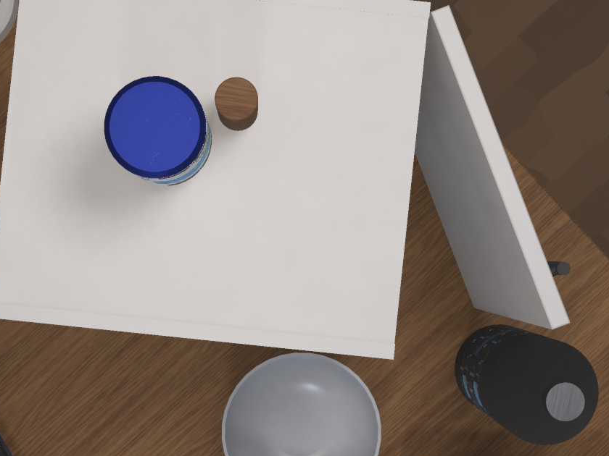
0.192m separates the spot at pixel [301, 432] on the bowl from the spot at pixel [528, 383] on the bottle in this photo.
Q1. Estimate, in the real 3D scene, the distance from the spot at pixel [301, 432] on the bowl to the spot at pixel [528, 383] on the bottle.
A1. The straight-line distance between the spot at pixel [301, 432] on the bowl and the spot at pixel [528, 383] on the bottle is 0.192m.

